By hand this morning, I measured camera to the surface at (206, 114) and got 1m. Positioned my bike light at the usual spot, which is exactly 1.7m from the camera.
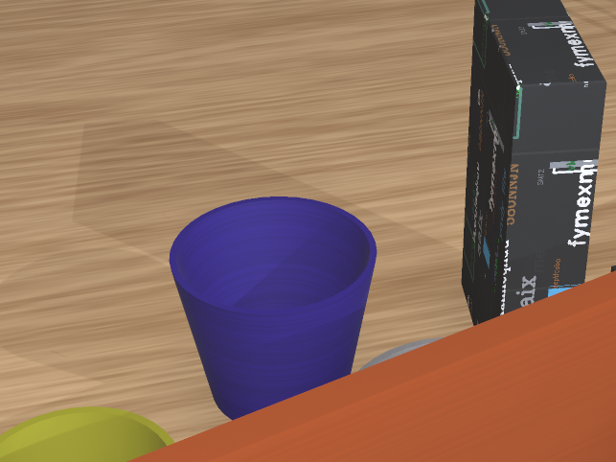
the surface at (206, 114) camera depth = 1m
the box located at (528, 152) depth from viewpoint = 0.639m
